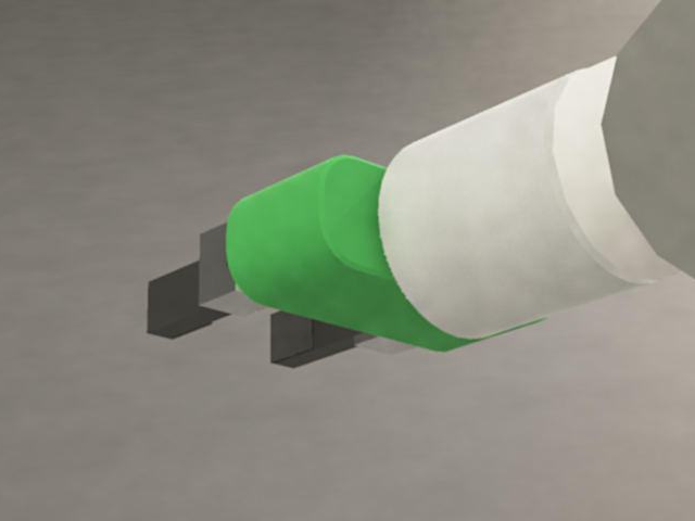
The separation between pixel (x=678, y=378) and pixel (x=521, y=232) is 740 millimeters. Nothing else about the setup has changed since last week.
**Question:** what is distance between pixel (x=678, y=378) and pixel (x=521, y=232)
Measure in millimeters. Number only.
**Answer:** 740

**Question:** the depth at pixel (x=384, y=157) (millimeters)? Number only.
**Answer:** 1857

